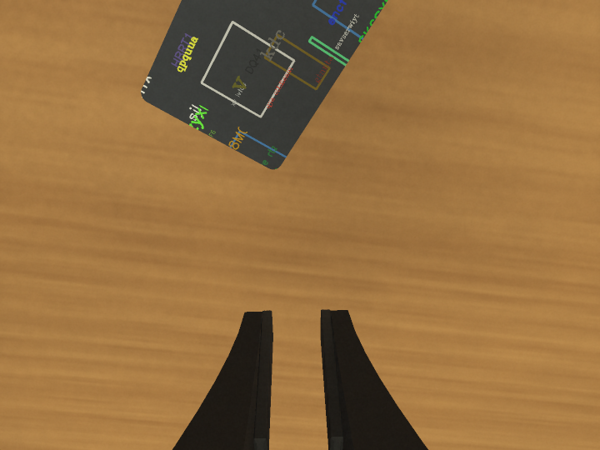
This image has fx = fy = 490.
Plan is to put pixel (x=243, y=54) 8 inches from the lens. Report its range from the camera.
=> 6.2 inches
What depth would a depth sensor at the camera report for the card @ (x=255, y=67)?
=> 6.3 inches
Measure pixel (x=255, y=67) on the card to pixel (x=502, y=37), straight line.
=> 3.2 inches
